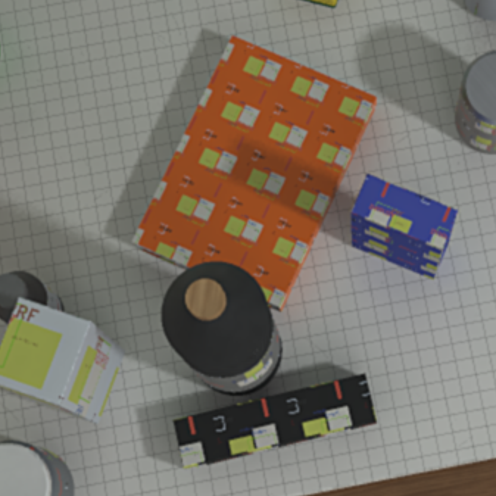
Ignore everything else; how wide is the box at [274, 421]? 0.05 m.
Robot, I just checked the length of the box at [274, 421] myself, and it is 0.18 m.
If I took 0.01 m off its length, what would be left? 0.17 m.
